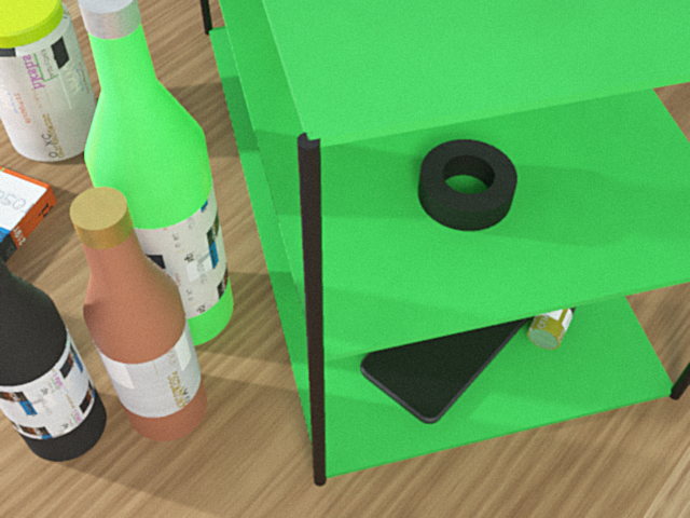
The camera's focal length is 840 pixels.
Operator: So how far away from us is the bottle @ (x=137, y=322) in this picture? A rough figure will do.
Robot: Close to 0.5 m.
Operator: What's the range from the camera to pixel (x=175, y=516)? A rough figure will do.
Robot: 0.58 m from the camera.
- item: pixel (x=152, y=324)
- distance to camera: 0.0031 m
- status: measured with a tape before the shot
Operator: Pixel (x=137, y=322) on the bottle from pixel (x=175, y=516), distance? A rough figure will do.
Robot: Approximately 0.17 m.
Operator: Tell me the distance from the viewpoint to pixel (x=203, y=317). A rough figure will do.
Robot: I'd say 0.64 m.
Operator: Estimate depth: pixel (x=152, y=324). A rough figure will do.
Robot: About 0.5 m, going by the photo. Is 0.0031 m a typo?
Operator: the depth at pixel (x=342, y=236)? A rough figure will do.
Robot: 0.51 m from the camera.
